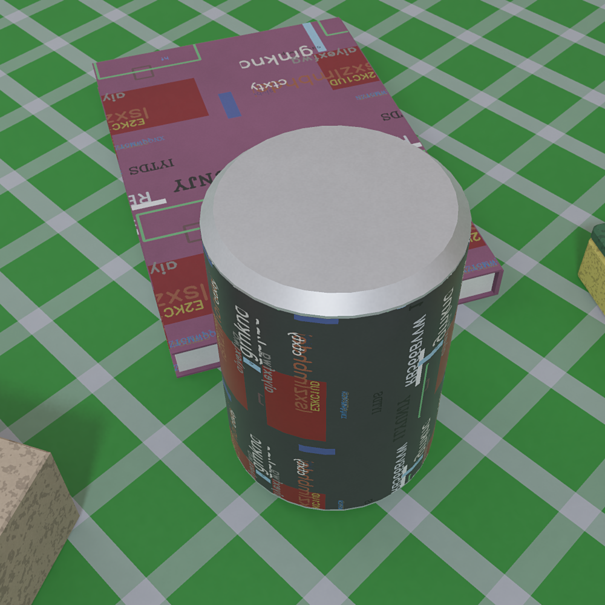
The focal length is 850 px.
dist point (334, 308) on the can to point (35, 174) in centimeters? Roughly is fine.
~25 centimetres.
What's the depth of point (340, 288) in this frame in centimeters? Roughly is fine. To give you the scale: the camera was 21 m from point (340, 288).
Roughly 21 centimetres. The 21 m figure must have the wrong number or unit.
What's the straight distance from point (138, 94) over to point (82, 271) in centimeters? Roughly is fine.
~11 centimetres.
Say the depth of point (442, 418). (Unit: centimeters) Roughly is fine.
~31 centimetres.
